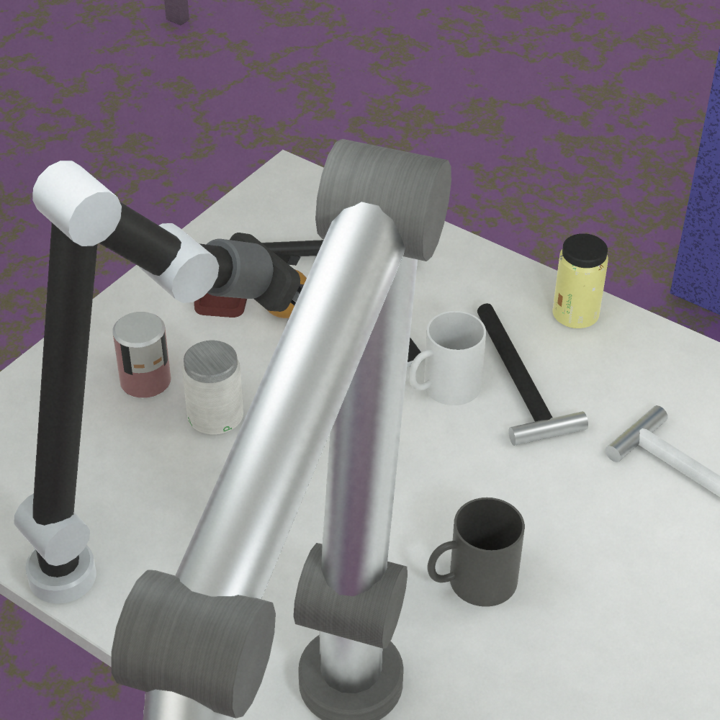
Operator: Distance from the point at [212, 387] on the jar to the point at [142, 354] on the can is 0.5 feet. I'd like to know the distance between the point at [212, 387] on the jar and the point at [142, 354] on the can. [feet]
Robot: 0.5 feet
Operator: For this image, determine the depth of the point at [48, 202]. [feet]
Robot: About 6.1 feet
